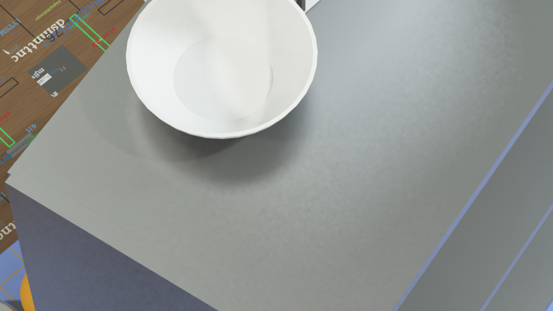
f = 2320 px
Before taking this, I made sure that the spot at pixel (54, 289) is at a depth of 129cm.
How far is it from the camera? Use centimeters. 129
